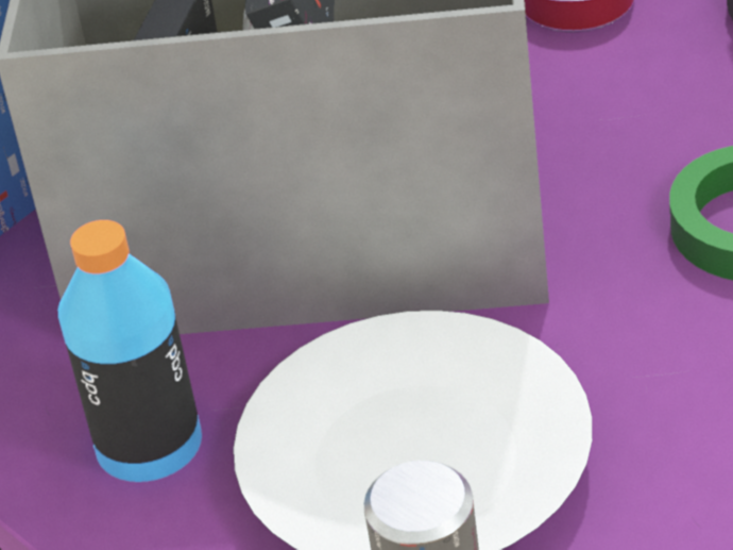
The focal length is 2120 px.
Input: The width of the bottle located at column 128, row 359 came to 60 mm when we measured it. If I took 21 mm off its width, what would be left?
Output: That comes to 39 mm.
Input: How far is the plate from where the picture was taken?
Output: The distance between the lens and the plate is 1206 mm.
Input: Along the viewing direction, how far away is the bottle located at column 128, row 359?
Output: The range from the camera to the bottle located at column 128, row 359 is 1137 mm.
